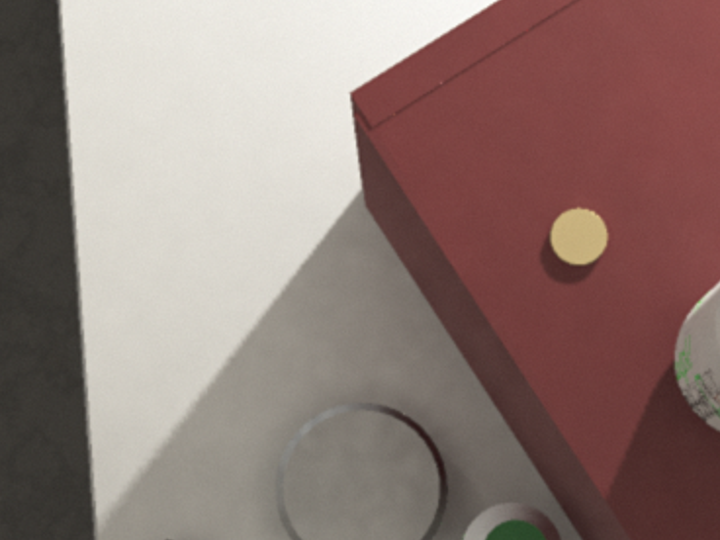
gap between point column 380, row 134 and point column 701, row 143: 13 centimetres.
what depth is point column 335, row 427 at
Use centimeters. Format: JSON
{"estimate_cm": 100}
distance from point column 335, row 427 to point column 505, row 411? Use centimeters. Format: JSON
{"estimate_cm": 8.2}
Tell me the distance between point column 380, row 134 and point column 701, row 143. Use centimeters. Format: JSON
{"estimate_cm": 13}
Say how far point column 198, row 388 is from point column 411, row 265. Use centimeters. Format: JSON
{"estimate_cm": 12.6}
